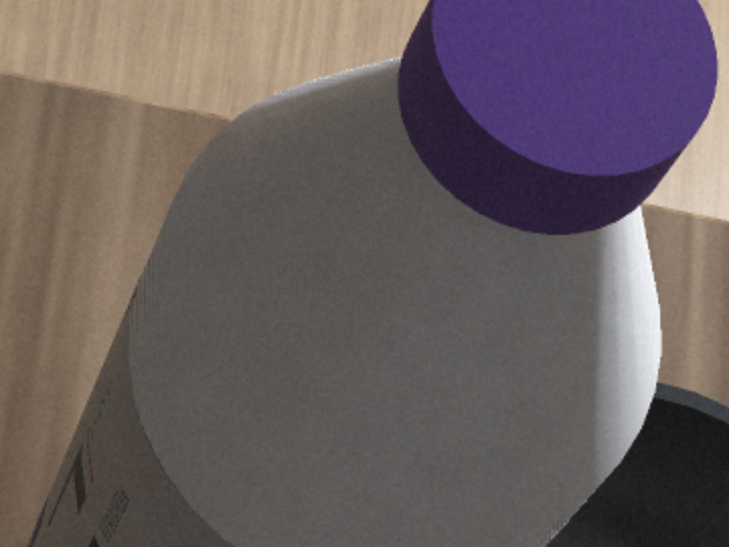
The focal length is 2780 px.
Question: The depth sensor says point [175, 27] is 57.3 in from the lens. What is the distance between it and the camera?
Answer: 57.3 in

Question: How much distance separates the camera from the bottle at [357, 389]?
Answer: About 12.5 in

